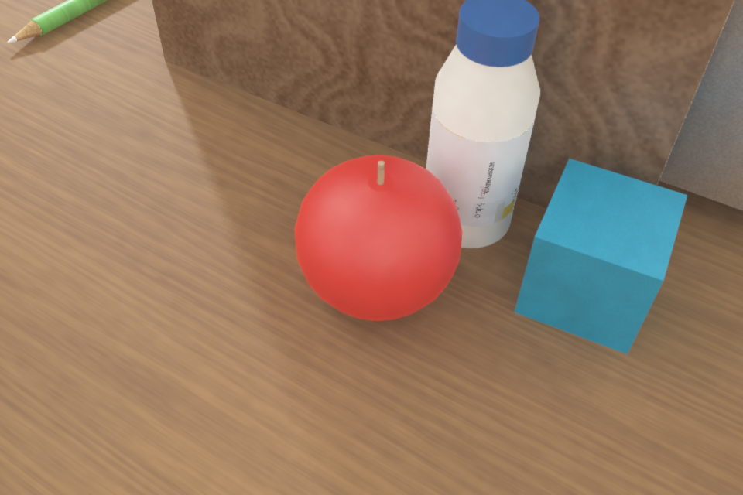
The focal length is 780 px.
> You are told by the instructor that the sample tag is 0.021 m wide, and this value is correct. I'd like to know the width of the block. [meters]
Approximately 0.049 m.
